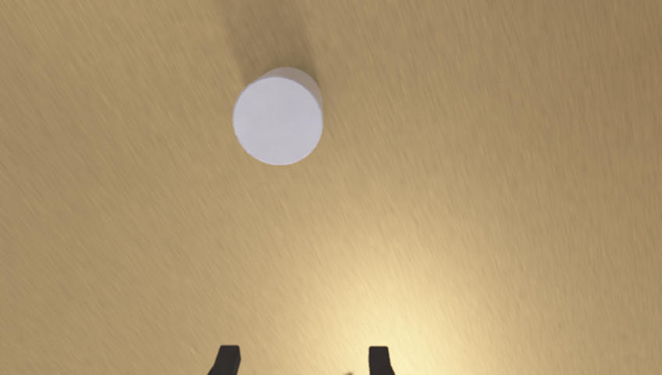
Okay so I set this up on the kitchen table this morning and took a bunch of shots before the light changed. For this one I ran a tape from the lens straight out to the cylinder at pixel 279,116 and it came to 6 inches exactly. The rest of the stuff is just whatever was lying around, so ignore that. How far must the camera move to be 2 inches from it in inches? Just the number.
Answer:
4
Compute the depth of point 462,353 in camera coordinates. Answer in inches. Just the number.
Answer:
10
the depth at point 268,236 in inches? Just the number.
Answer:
9
